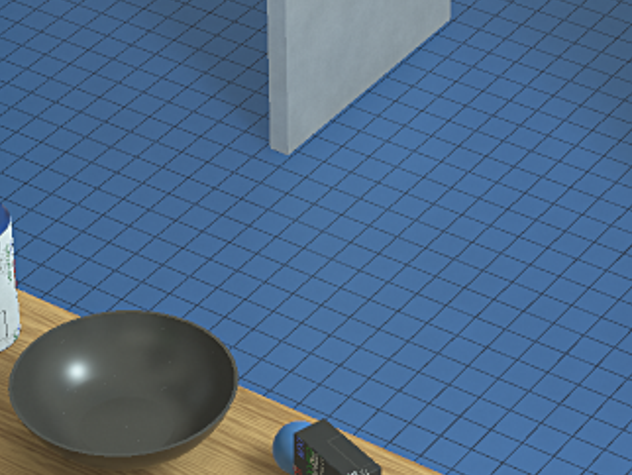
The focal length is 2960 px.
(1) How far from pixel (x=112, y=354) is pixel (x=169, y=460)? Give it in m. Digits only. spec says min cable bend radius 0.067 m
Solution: 0.15
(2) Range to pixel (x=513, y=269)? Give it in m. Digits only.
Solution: 3.98
